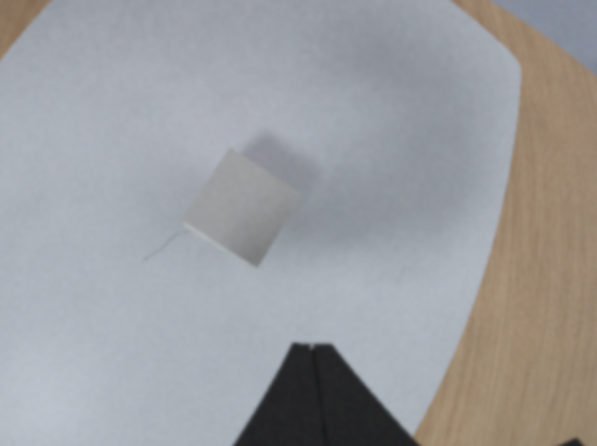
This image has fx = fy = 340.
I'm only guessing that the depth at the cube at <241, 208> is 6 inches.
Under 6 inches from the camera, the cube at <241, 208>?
yes

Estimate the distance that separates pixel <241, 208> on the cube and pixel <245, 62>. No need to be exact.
3 inches

